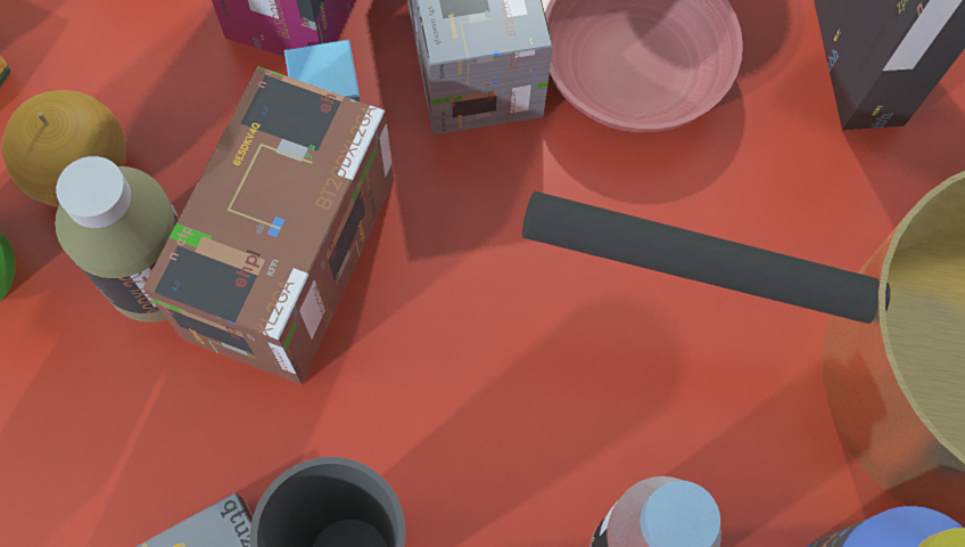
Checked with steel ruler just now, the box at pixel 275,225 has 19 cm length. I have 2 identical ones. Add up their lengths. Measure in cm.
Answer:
38 cm.
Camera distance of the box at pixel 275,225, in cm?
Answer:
About 70 cm.
